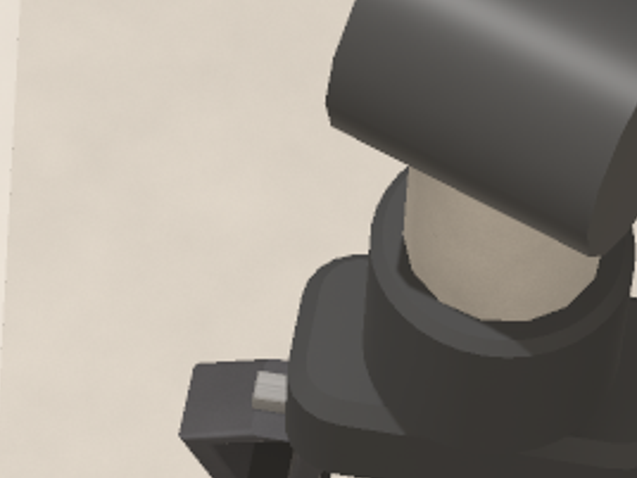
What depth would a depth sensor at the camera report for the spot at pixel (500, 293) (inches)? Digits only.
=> 41.1
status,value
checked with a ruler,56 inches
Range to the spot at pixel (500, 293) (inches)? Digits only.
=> 56
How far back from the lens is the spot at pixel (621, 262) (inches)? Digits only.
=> 57.1
